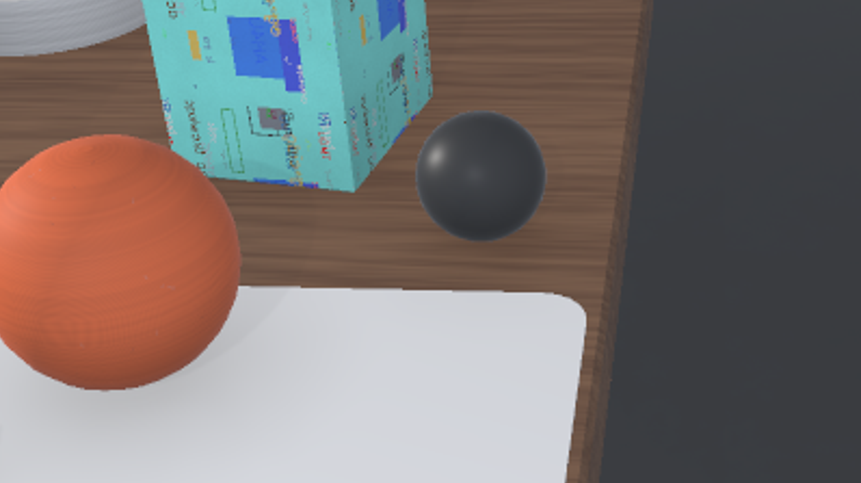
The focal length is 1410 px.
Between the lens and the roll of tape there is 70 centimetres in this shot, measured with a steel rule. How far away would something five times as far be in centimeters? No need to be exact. 350
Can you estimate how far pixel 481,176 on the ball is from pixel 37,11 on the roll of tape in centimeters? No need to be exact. 32
